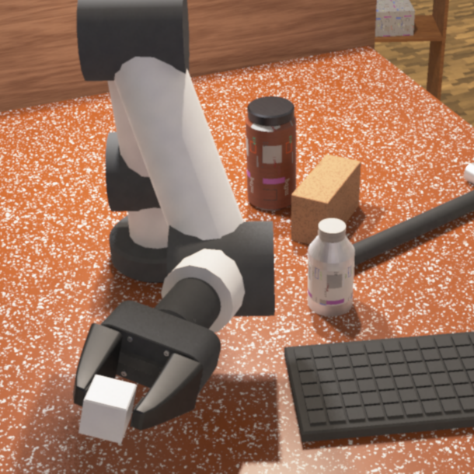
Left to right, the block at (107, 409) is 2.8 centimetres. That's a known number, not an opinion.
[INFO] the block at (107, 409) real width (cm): 2.8
